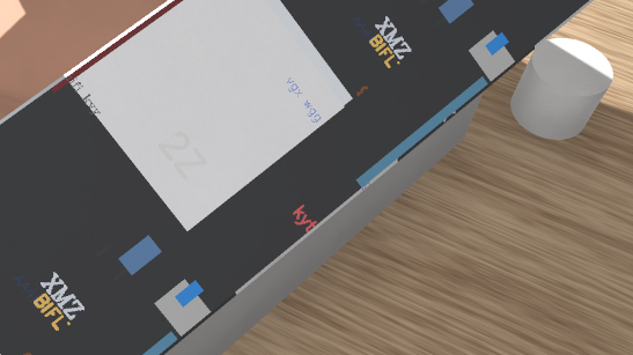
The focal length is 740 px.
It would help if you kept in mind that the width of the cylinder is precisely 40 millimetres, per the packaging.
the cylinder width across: 40 millimetres
